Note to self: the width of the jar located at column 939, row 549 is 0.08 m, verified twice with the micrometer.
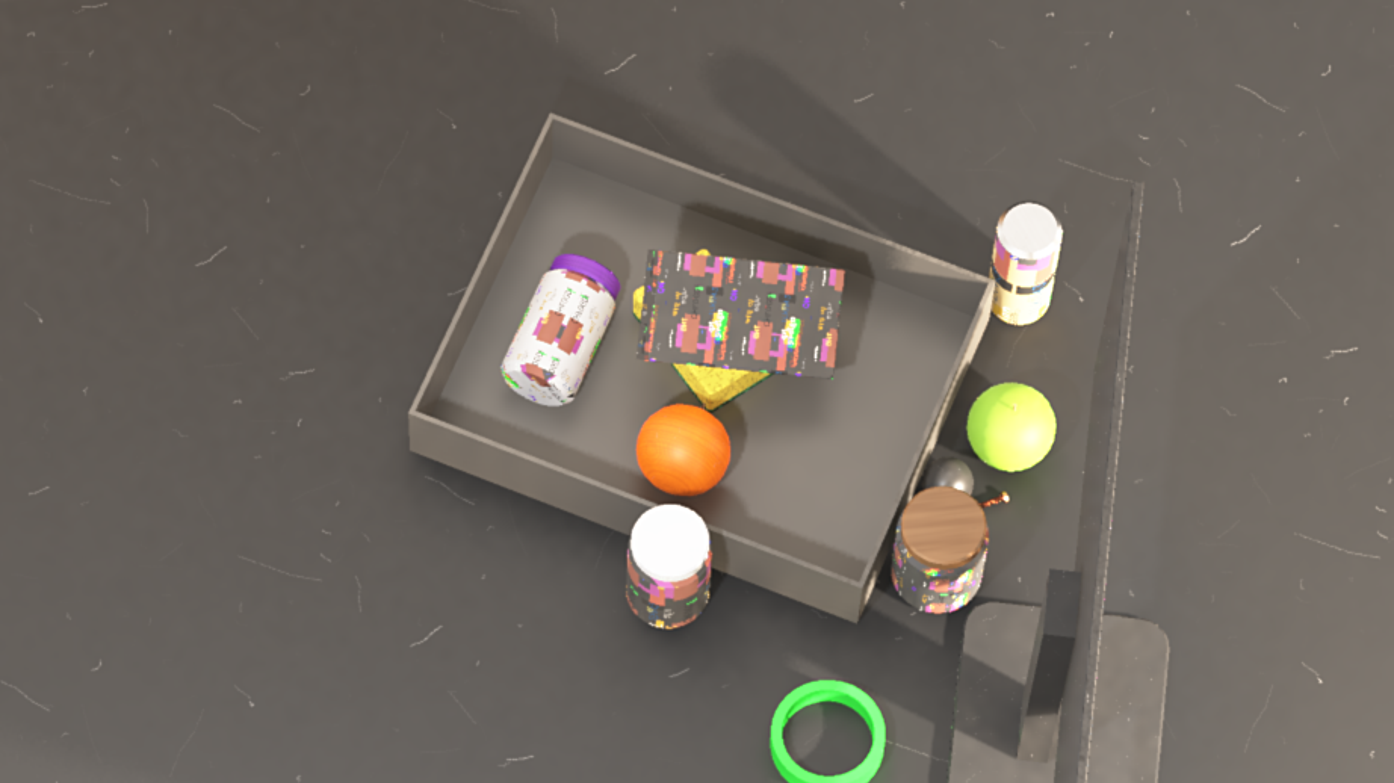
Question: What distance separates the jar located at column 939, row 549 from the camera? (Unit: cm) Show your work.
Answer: Actual size ≈ 8.0 cm, as given
Endpoints: (896, 543), (984, 555)
Size in pixels = √((984 − 896)² + (555 − 543)²) = 89 px
Focal length ≈ 5990 px
Depth = focal length × actual size / size in pixels = 5990 × 8.0 / 89 = 538.4 cm
